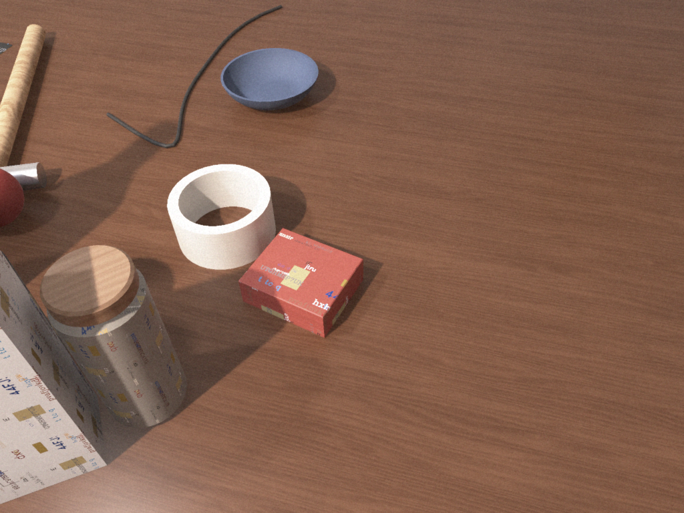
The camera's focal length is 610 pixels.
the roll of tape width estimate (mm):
91
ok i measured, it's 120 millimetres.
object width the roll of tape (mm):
120
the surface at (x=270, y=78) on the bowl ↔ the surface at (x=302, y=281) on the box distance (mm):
478
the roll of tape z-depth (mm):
809
